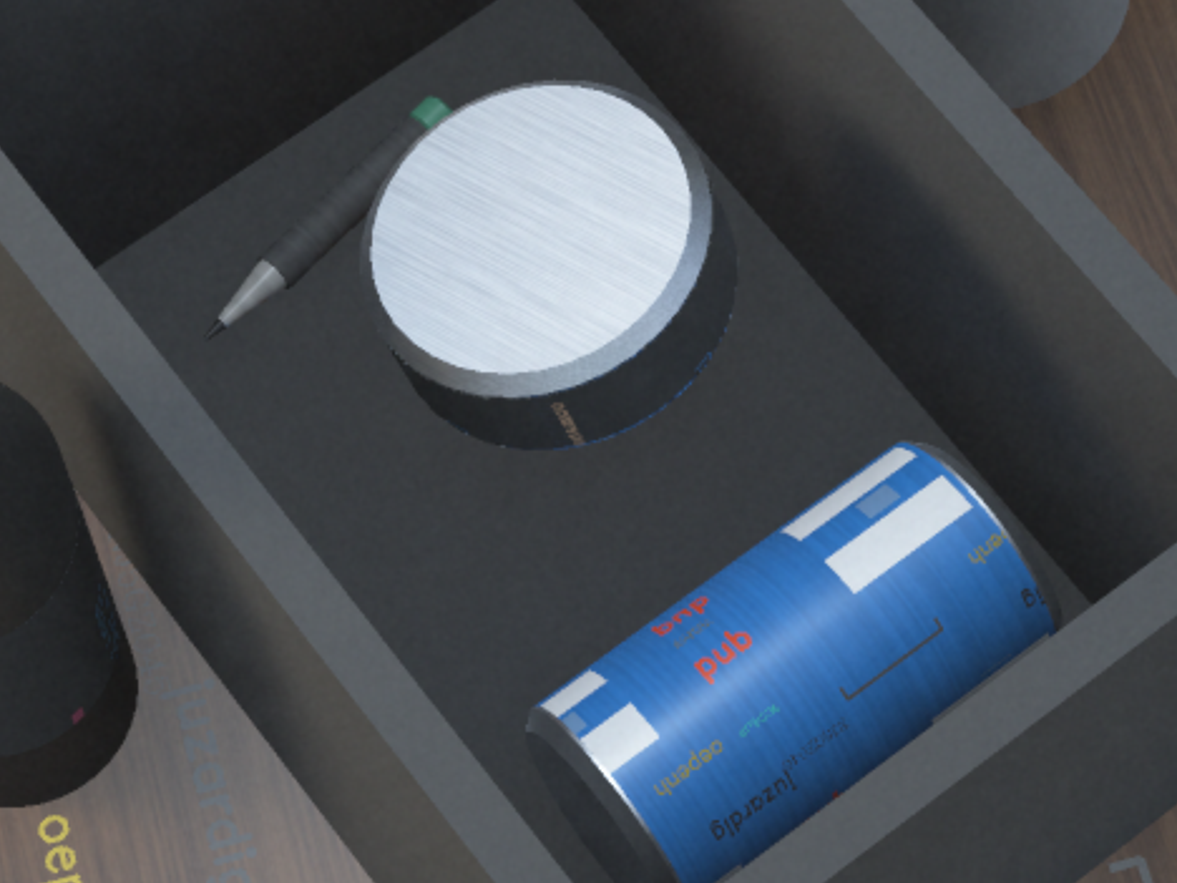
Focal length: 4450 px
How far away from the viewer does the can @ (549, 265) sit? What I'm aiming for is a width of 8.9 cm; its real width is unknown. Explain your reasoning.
Real size ≈ 8.3 cm
Opposite edges: (395, 358), (705, 172)
Apparent size = √((705 − 395)² + (358 − 172)²) = 362 px
Depth = focal length × real size ÷ apparent size = 4450 × 8.3 ÷ 362 = 102.0 cm
